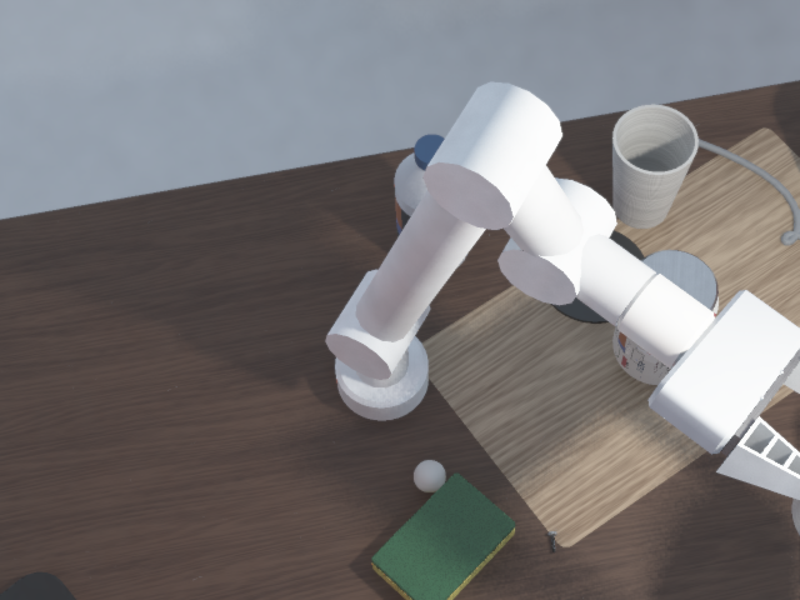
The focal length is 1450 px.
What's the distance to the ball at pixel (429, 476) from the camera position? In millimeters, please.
1222
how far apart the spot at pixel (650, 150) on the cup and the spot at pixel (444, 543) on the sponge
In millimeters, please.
419
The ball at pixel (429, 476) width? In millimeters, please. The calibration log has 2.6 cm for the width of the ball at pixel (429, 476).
26
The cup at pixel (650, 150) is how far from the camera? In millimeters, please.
1319
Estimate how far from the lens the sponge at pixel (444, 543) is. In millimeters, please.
1175
